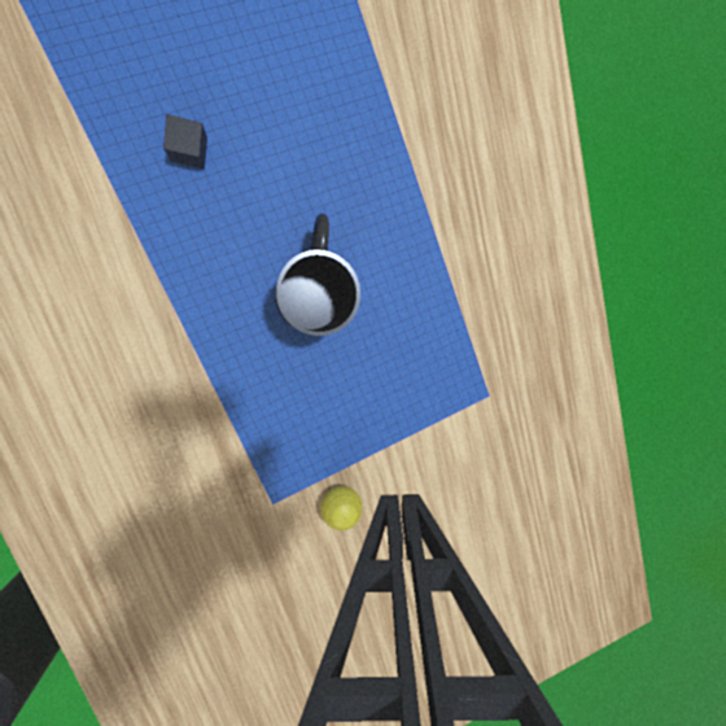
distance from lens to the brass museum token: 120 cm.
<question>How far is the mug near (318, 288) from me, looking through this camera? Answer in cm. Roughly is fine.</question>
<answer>36 cm.</answer>
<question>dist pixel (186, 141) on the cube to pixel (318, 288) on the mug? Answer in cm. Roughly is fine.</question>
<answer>That's roughly 16 cm.</answer>
